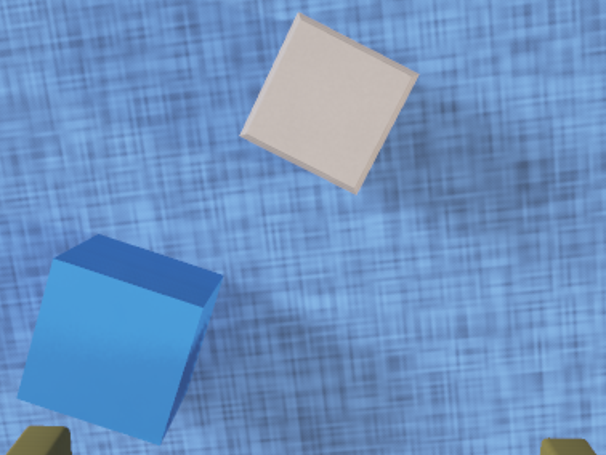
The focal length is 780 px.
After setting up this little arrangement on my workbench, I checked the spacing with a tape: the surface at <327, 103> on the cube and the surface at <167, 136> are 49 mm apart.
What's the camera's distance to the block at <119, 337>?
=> That's 166 mm.
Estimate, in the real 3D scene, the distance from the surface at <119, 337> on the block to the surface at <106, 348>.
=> 4 mm
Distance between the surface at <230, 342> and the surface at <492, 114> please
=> It comes to 87 mm.
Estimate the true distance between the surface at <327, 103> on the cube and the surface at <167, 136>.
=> 49 mm
